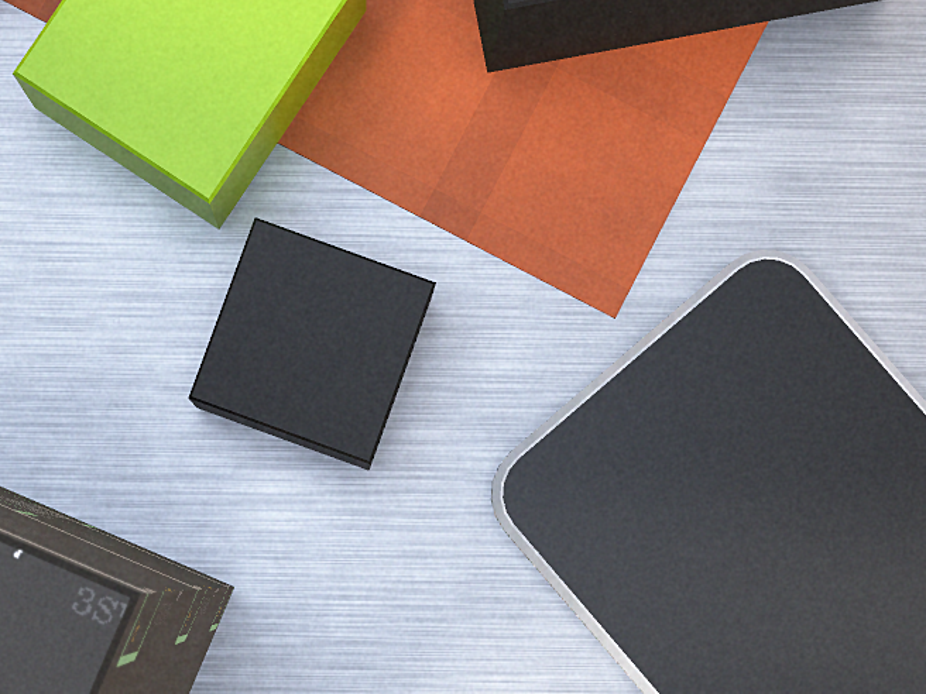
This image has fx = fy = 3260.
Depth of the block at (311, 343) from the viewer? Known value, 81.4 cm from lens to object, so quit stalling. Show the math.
Depth ~ 81.4 cm (as stated)
No estimate is needed, so the answer is 81.4 cm.
